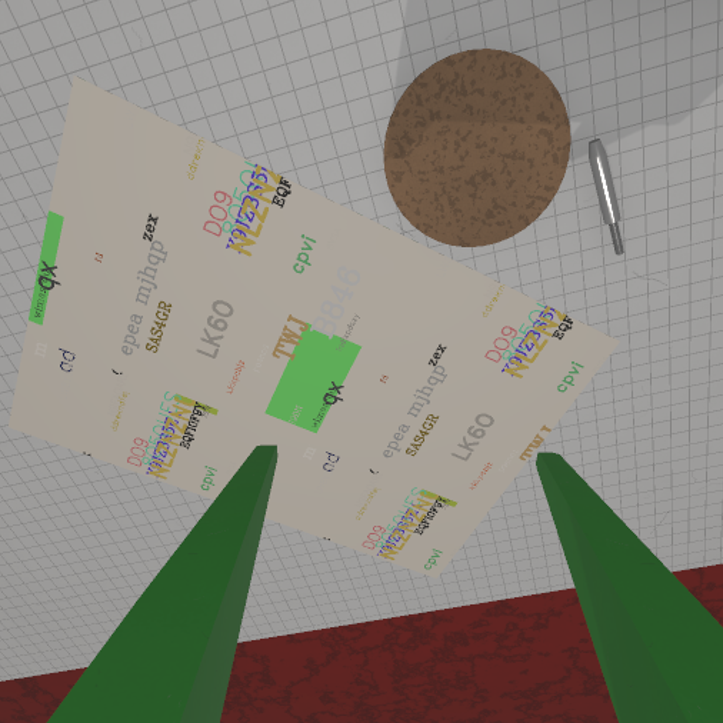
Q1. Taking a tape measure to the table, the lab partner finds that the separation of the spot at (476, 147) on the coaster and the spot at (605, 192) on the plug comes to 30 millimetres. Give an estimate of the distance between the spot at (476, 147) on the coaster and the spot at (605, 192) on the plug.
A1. 30 millimetres

